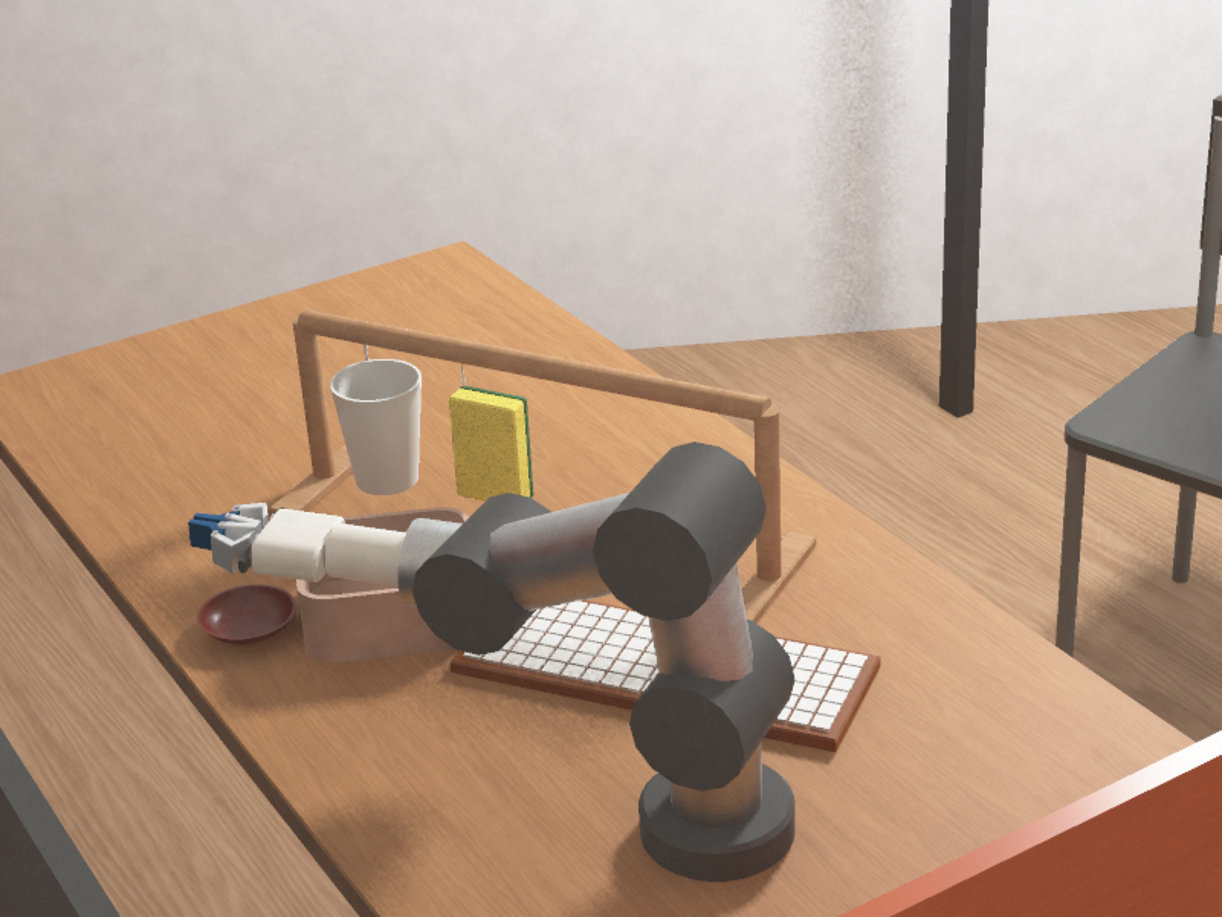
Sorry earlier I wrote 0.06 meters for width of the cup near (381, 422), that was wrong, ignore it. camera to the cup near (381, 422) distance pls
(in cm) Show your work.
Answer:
Physical span: about 7.5 cm
Opposite edges: (341, 427), (419, 427)
Span in pixels = 419 - 341 = 78 px
Focal length: about 2180 px
Distance from the camera = focal length * physical span / span in pixels = 2180 * 7.5 / 78 = 209.6 cm
